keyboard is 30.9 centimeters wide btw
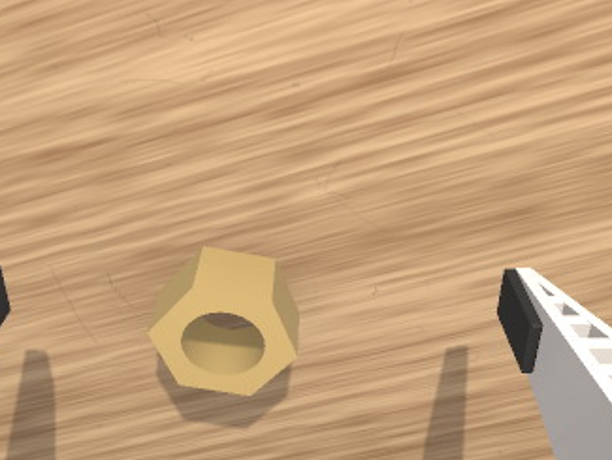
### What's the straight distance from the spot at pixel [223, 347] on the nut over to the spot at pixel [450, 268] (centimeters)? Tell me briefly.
I'd say 6.3 centimeters.

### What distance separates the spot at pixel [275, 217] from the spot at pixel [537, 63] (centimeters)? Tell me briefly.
I'd say 6.9 centimeters.

